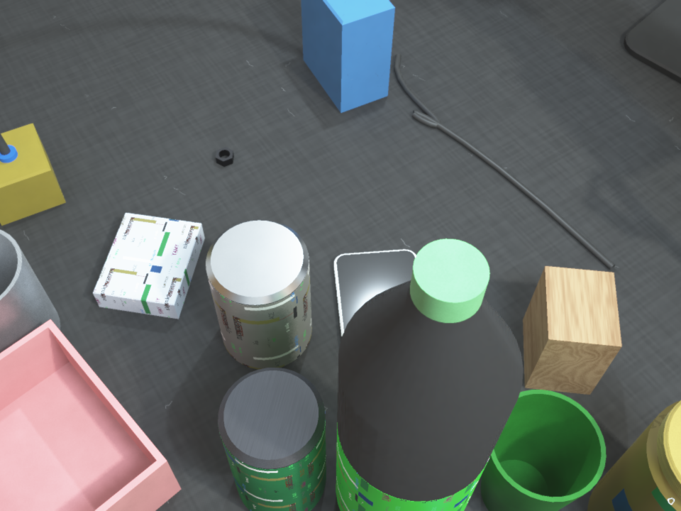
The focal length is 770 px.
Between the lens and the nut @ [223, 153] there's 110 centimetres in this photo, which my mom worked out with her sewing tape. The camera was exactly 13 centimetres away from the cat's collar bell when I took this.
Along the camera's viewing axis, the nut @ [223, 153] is 110 centimetres out.
